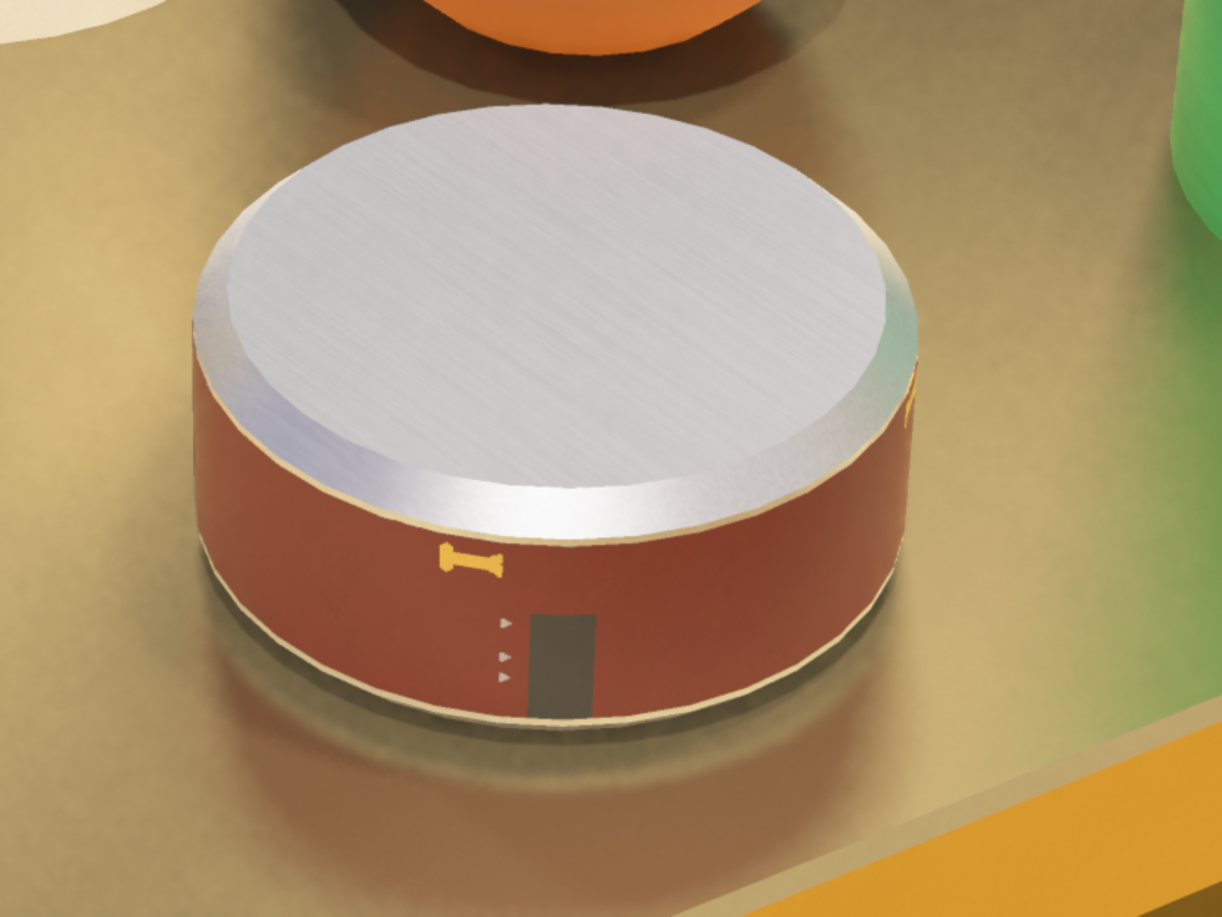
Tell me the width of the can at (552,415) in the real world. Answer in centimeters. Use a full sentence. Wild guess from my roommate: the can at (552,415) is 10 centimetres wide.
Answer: Width-wise, the can at (552,415) comes in at 8.3 centimetres.
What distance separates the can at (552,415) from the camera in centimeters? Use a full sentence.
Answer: The depth at the can at (552,415) is 65.6 centimetres.
